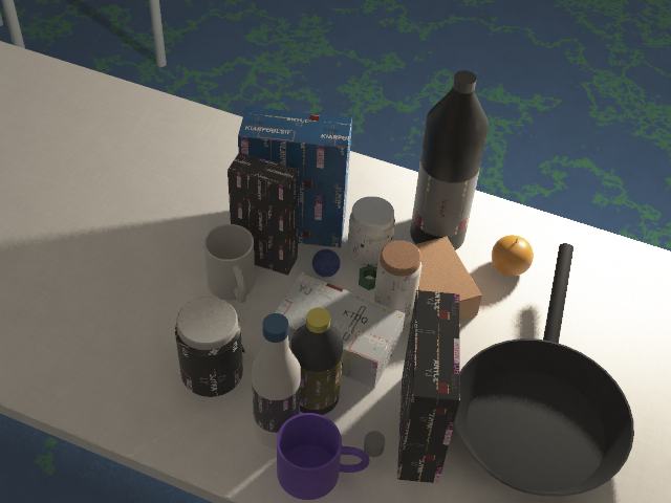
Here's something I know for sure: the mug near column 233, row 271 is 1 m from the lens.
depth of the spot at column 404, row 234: 1.11 m.
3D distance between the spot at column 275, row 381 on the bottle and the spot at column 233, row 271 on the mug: 0.2 m.
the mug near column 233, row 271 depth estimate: 1 m.
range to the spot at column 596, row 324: 1.03 m.
